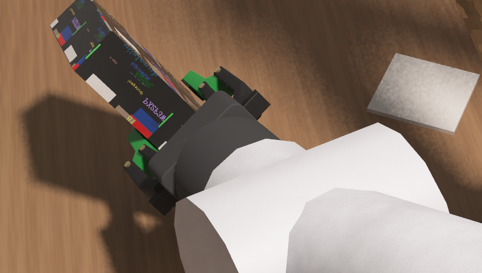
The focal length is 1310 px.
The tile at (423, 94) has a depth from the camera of 106.9 centimetres.
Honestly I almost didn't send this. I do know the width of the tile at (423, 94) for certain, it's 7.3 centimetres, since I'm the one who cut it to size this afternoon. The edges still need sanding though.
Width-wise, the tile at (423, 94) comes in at 7.3 centimetres.
